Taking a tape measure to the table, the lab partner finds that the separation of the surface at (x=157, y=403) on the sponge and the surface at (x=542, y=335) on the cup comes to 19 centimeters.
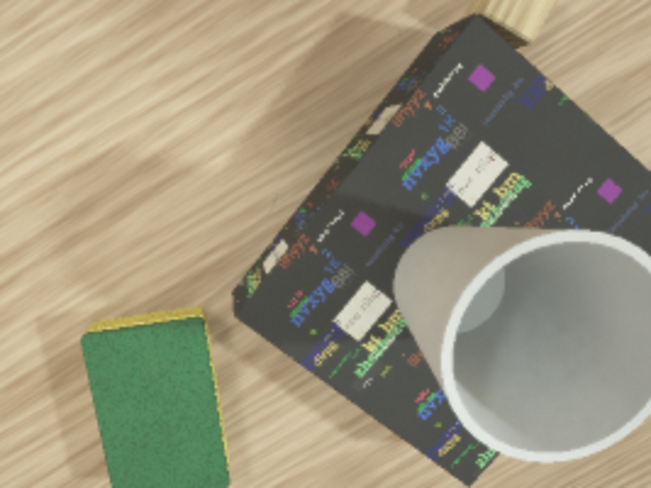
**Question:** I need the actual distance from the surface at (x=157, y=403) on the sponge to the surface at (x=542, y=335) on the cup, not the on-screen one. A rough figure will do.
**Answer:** 19 centimeters

